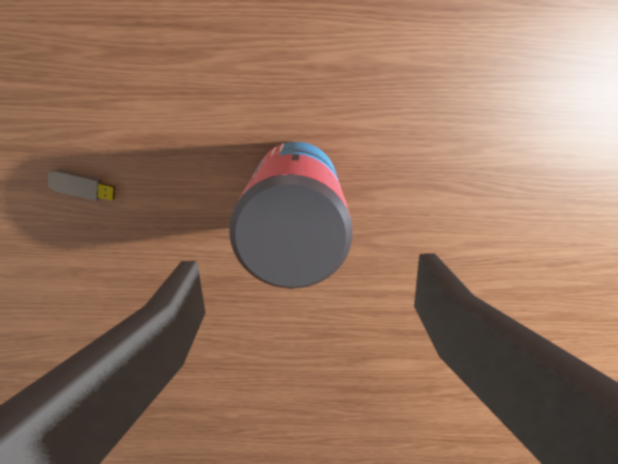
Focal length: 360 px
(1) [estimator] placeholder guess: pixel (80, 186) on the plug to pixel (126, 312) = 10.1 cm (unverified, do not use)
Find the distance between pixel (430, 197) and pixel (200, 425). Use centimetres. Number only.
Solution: 35
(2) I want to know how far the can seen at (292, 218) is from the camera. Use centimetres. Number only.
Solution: 18.5
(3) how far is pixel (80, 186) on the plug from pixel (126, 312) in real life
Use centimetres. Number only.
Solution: 12.8
